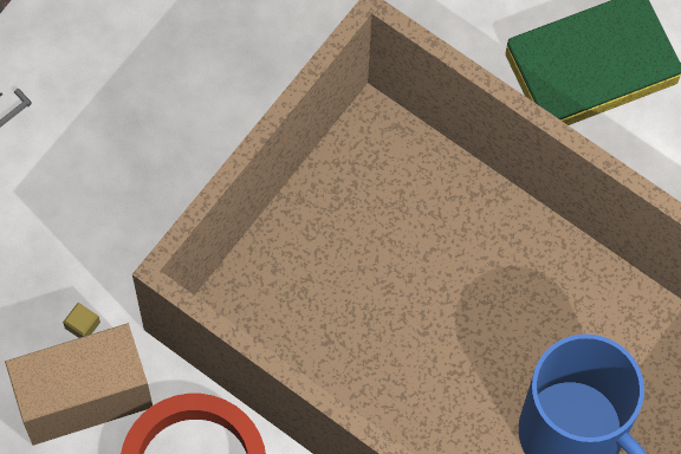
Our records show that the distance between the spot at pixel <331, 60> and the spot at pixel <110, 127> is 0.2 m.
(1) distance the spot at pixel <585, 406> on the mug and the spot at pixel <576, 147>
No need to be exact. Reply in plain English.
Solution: I get 0.2 m.
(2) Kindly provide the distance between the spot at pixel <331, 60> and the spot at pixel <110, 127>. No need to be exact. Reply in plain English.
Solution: I get 0.2 m.
